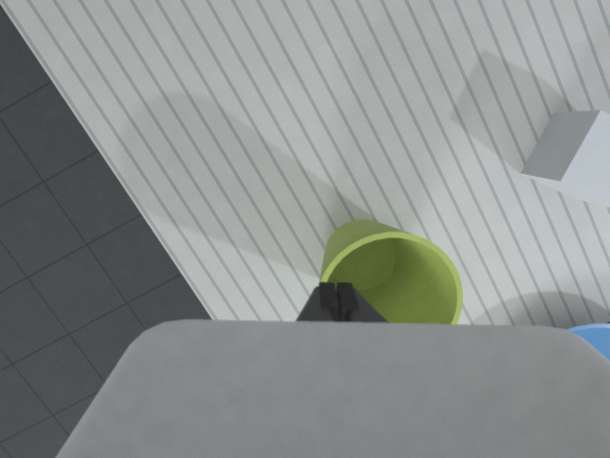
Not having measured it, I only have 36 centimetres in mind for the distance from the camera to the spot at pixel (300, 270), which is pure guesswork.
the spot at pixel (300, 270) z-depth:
30 centimetres.
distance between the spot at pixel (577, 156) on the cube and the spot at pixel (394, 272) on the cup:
12.8 centimetres.
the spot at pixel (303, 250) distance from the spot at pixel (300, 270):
1.4 centimetres.
